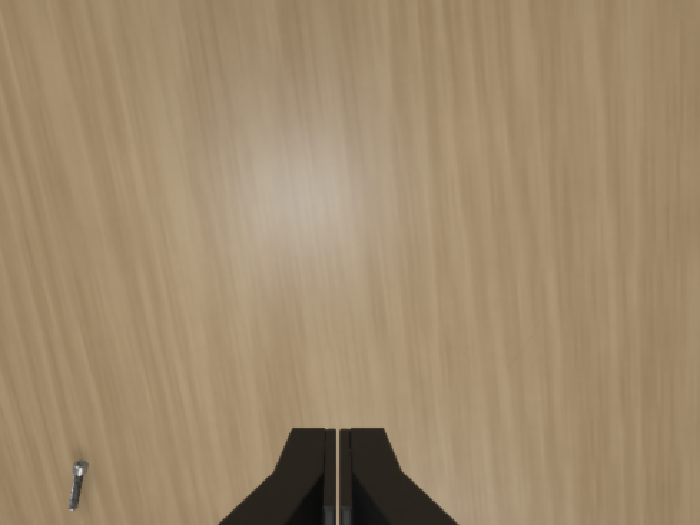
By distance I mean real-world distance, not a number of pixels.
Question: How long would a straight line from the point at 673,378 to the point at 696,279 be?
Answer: 3.3cm

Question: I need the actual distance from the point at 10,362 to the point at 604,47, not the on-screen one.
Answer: 20.5cm

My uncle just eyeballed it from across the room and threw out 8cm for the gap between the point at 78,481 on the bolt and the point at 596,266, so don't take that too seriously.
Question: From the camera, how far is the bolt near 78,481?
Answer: 18.9cm

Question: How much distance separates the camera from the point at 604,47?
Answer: 16.2cm

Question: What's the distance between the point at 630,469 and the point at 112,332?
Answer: 17.5cm

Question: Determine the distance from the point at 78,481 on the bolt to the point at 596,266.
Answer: 18.1cm

